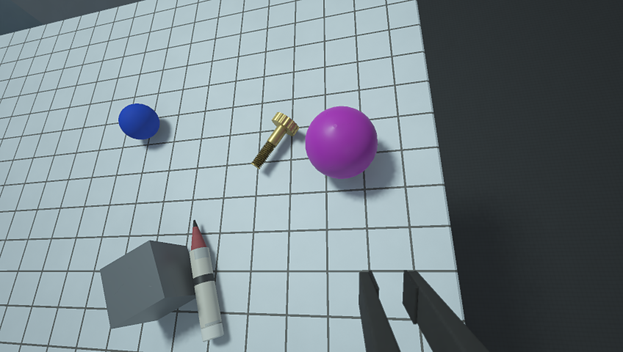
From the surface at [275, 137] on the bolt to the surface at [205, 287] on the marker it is 159 mm.
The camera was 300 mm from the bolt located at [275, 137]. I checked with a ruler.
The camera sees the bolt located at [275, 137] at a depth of 300 mm.
